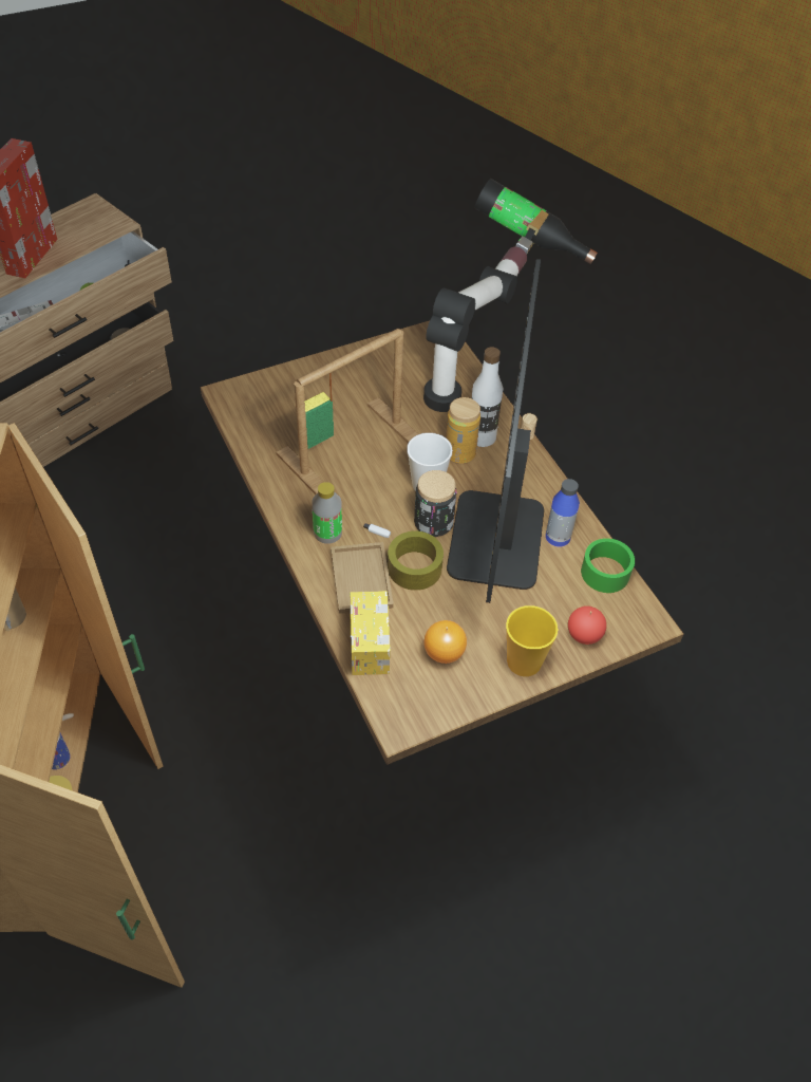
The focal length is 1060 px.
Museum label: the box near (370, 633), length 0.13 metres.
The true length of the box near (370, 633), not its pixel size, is 0.13 metres.
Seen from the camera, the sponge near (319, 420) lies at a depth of 1.85 metres.
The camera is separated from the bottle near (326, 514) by 1.77 metres.
